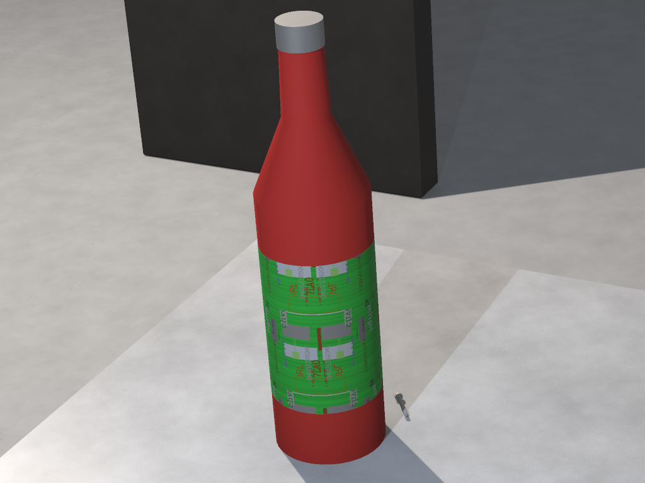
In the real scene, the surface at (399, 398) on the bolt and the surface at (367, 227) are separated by 169 mm, point to point.
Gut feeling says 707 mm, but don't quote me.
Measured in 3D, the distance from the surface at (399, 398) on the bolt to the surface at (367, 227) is 169 mm.
